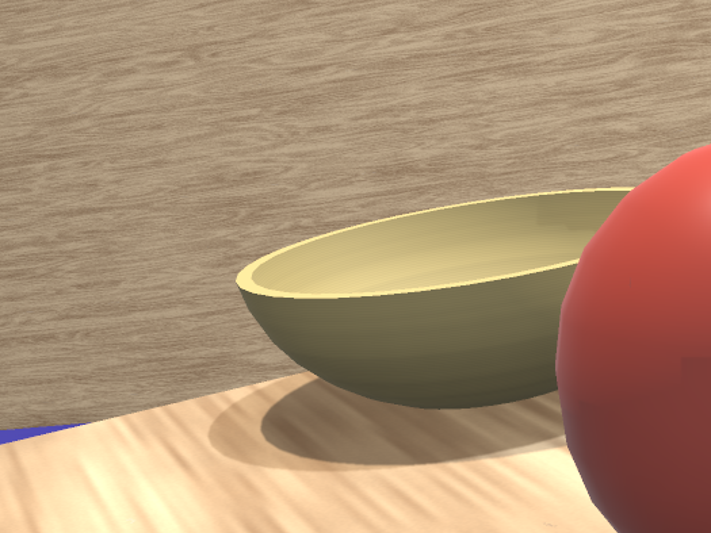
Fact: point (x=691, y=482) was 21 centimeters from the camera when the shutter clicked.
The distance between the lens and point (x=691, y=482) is 21 centimeters.
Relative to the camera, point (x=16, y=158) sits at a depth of 463.4 centimeters.
